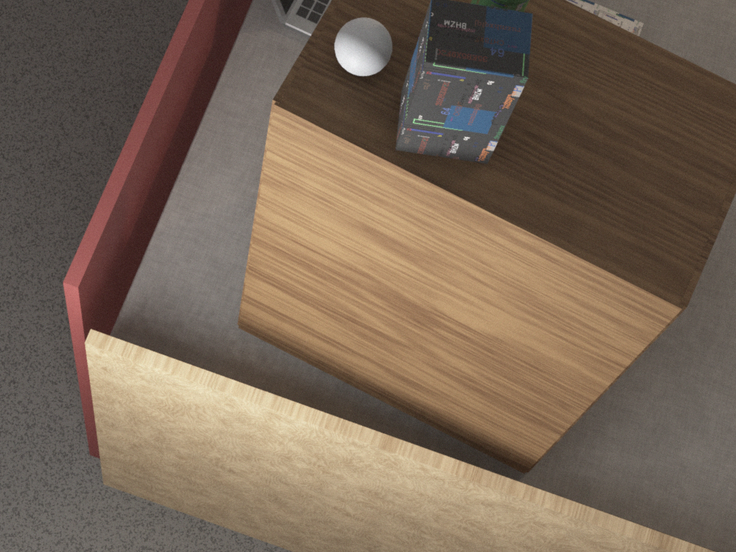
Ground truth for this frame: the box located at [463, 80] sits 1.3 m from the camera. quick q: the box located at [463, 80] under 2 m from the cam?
yes
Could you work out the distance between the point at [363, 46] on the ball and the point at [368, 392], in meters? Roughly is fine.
0.7
